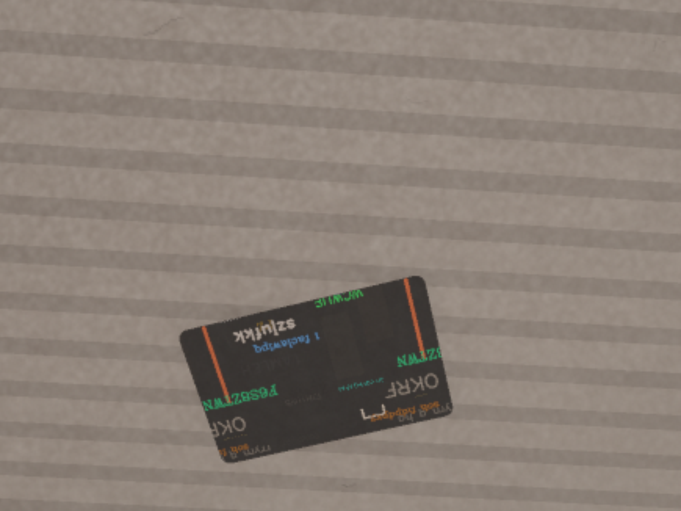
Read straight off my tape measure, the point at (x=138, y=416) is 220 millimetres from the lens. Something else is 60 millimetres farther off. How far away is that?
280 millimetres
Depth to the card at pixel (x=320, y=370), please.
roughly 214 millimetres
